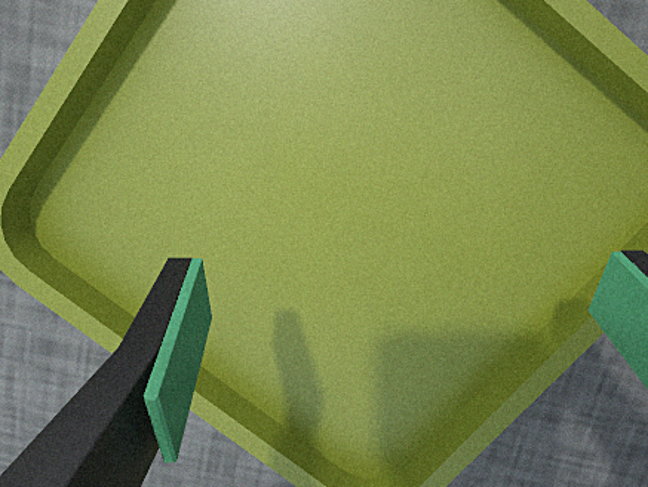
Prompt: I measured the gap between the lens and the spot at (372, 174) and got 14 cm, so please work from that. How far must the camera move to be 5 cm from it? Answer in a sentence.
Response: That comes to 9 cm.

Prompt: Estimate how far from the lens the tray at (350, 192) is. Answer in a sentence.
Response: The camera is separated from the tray at (350, 192) by 14 cm.

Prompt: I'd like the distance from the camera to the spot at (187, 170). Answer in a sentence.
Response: The camera is separated from the spot at (187, 170) by 14 cm.

